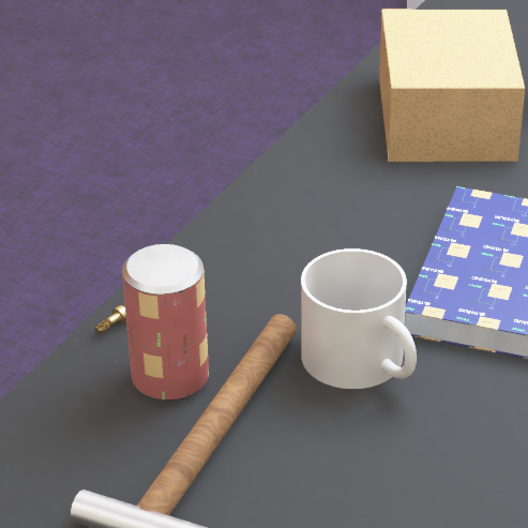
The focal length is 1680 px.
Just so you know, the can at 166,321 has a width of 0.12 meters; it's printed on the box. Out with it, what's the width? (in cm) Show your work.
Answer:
True size = 12.0 cm (as stated)
There's nothing to calculate: the width is 12.0 cm.
